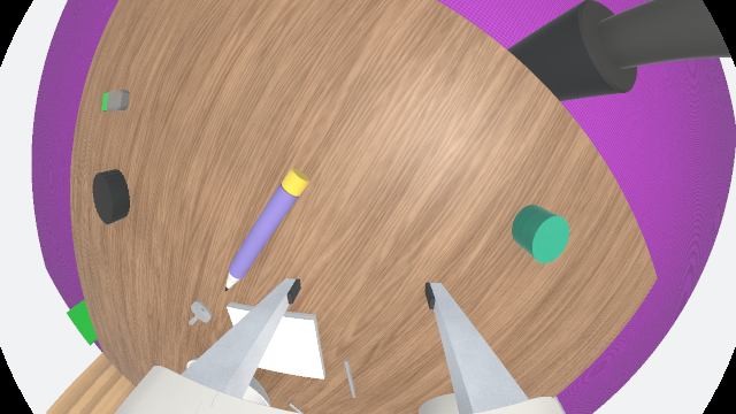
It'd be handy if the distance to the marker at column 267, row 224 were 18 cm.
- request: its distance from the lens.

15.9 cm.

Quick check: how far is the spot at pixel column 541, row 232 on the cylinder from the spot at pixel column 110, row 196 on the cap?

roughly 38 cm

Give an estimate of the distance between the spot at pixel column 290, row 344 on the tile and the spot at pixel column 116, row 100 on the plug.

roughly 30.3 cm

